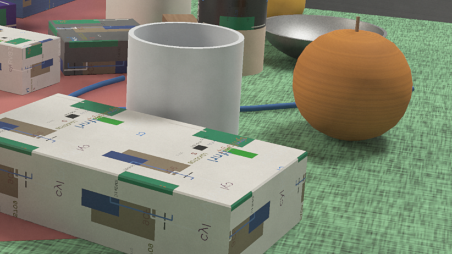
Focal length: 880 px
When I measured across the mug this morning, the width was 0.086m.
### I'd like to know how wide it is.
Using the given value, 0.086m.

